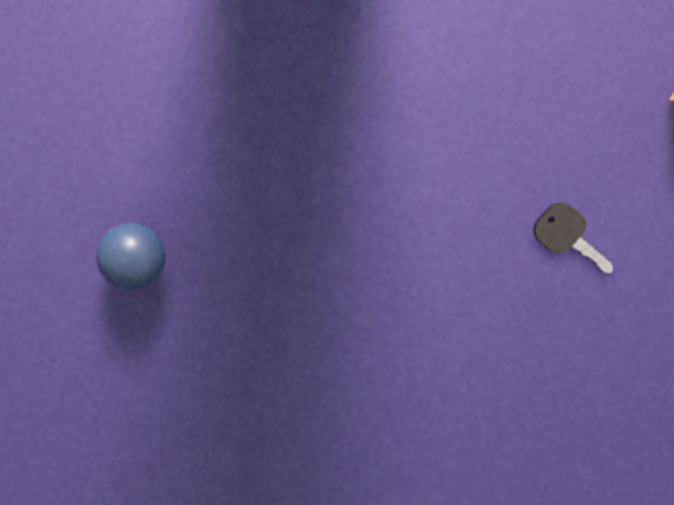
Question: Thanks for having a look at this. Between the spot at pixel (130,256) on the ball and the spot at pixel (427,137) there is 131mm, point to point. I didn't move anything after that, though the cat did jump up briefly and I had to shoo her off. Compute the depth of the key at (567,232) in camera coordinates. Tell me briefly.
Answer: It's 241mm away.

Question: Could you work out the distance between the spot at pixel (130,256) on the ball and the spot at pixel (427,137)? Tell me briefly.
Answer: It comes to 131mm.

